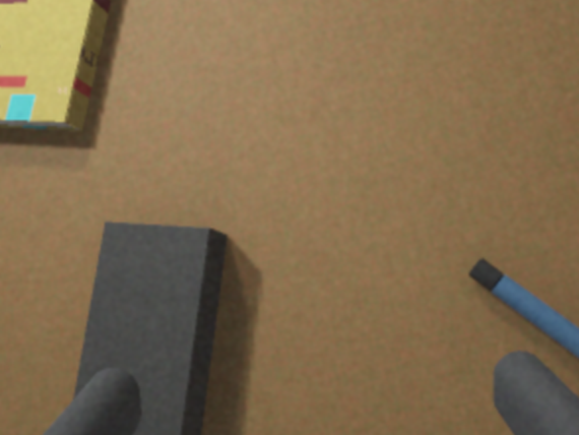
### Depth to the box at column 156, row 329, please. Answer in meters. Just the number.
0.282

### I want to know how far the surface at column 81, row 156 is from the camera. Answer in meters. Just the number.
0.347

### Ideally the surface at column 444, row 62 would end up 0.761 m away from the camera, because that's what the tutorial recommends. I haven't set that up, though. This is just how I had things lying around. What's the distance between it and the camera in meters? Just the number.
0.291

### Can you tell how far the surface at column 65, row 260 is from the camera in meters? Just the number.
0.335

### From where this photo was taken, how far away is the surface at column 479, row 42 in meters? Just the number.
0.287

